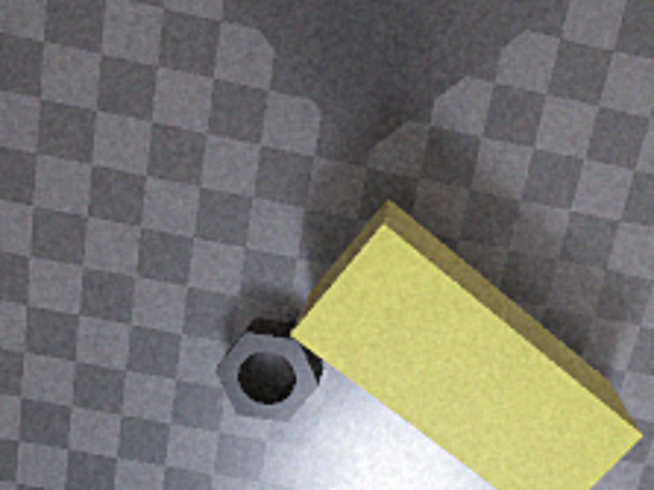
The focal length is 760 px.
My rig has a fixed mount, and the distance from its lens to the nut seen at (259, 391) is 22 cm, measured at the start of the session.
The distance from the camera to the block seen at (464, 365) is 18.1 cm.
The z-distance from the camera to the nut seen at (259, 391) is 22 cm.
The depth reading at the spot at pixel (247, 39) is 20.5 cm.
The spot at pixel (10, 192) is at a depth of 22.1 cm.
